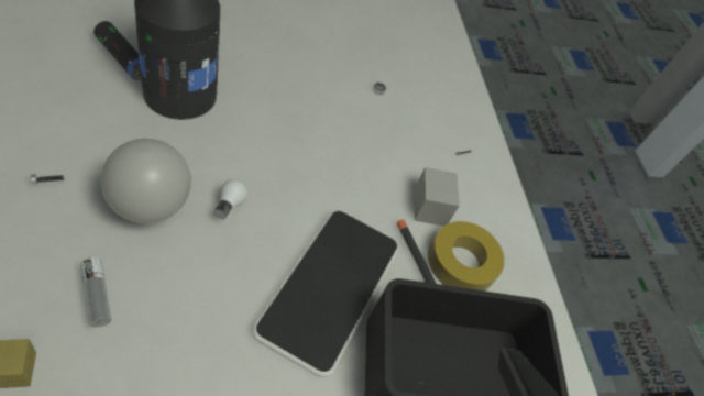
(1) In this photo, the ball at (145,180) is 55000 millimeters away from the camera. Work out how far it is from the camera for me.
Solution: 55000 millimeters can't be right. It looks like about 411 millimeters.
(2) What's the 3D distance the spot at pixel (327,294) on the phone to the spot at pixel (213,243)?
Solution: approximately 102 millimeters
